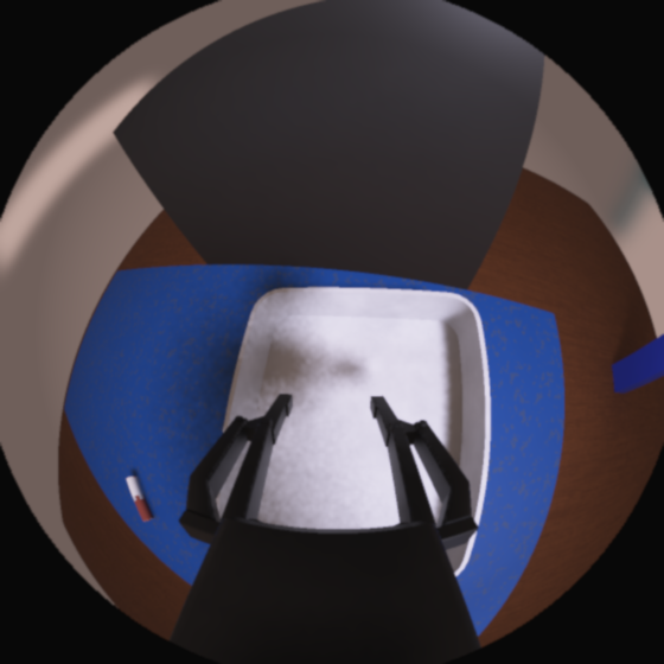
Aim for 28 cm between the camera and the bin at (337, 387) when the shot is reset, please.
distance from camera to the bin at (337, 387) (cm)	21.1
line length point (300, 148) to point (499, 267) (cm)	158.4
